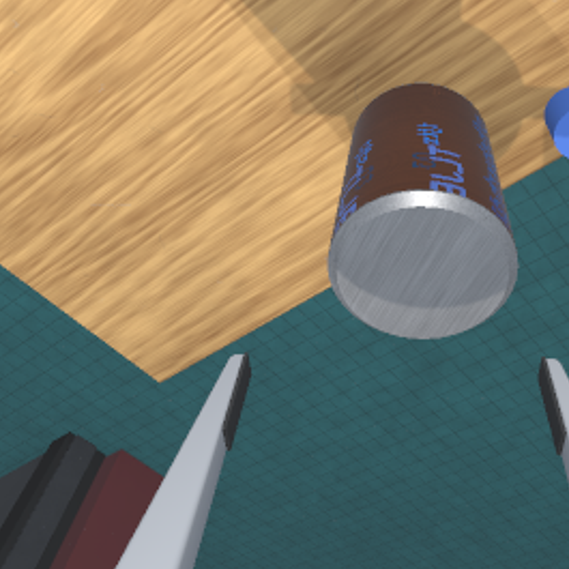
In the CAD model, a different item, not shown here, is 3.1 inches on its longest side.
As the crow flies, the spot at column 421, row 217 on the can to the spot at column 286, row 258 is 6.9 inches.
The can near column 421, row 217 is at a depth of 7.8 inches.
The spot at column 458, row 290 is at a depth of 8.6 inches.
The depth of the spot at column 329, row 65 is 10.9 inches.
